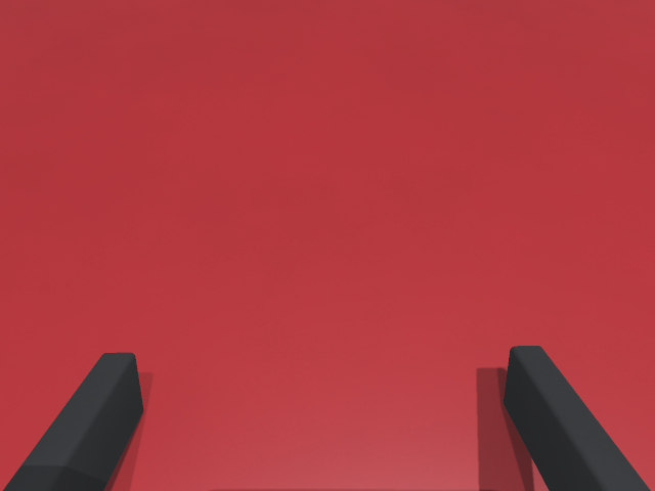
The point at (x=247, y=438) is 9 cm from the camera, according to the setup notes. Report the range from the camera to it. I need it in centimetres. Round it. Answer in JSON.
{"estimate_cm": 9}

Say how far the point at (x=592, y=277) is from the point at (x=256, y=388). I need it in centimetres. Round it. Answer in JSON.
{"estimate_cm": 7}

